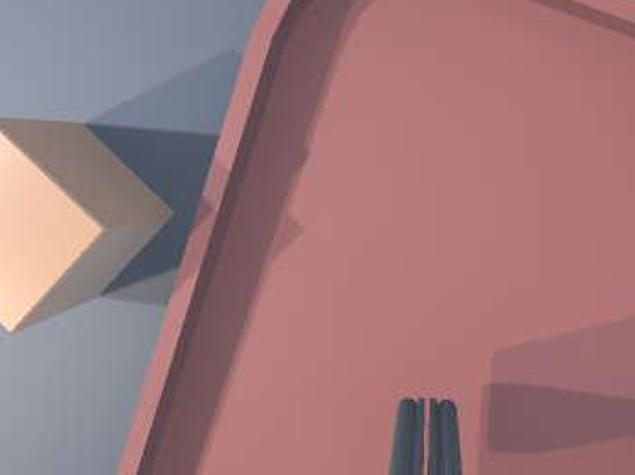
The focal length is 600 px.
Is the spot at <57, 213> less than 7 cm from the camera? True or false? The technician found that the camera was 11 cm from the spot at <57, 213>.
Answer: false
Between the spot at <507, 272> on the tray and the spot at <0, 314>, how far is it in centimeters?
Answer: 9
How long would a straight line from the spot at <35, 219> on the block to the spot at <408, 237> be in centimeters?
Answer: 7
